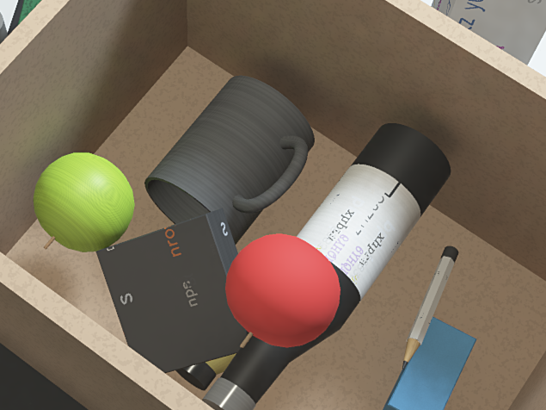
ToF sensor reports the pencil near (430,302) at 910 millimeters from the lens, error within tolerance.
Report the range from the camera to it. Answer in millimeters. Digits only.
910
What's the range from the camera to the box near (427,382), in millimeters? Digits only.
891
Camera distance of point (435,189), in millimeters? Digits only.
879
